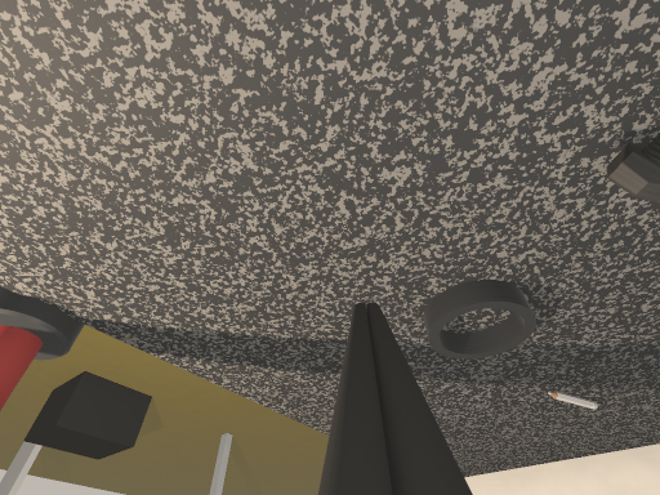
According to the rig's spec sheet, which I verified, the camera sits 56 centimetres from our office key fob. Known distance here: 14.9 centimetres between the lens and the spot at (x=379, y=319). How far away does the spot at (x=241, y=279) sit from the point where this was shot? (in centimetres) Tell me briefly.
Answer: The camera is 36.1 centimetres from the spot at (x=241, y=279).
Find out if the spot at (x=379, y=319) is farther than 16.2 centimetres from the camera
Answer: No
